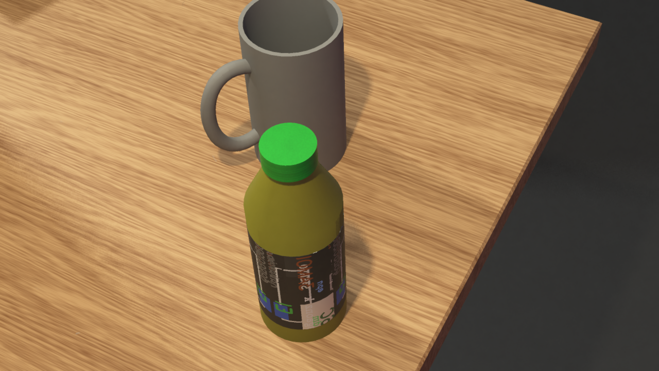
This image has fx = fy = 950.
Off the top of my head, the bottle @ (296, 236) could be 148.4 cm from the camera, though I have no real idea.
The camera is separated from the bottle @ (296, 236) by 50.1 cm.
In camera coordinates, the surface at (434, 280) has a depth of 60.8 cm.
